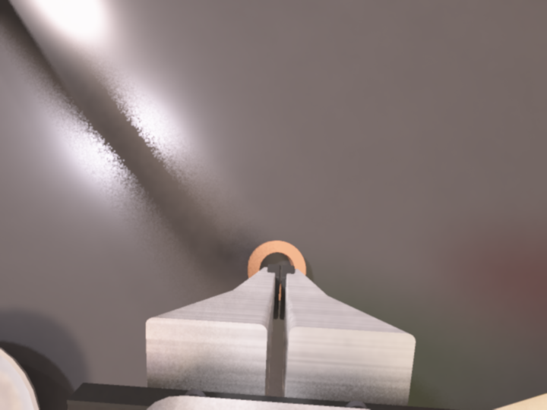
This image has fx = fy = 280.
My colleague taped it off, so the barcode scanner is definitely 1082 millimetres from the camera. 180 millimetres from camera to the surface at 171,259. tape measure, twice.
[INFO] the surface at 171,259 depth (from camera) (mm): 180
